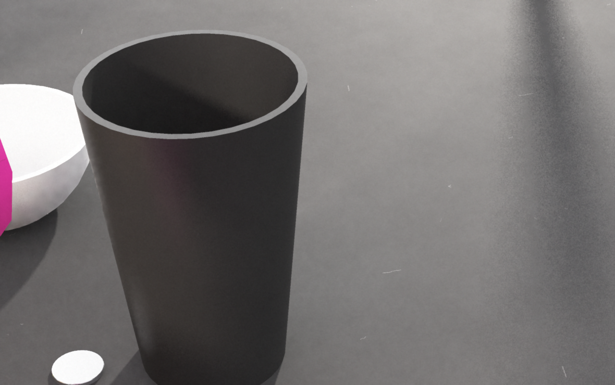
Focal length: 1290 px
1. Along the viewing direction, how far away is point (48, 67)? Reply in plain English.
Somewhere near 68.2 cm.
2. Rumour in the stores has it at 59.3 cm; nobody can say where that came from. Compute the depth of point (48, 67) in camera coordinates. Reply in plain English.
It's about 68.2 cm away.
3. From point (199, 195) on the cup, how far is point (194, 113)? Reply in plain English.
The distance is about 6.8 cm.
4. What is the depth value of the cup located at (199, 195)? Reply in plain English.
It's 40.1 cm away.
